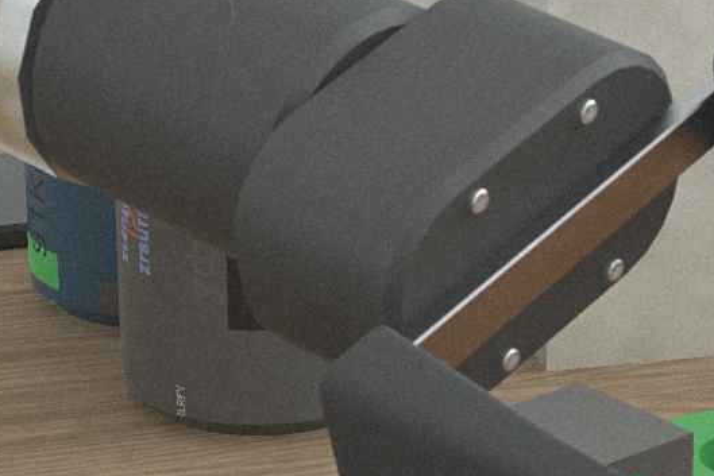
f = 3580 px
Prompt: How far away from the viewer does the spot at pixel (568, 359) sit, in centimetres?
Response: Roughly 103.6 cm.

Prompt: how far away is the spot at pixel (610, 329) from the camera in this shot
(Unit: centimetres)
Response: Estimated at 103.5 cm.

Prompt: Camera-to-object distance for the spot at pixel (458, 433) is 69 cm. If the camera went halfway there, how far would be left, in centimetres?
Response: That would be 34.5 cm.

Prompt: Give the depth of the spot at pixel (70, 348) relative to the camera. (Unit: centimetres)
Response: 106.1 cm from the camera.

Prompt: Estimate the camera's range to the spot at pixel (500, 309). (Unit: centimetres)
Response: 73.7 cm.

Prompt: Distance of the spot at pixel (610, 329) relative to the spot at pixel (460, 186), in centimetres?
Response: Straight line: 32.1 cm.

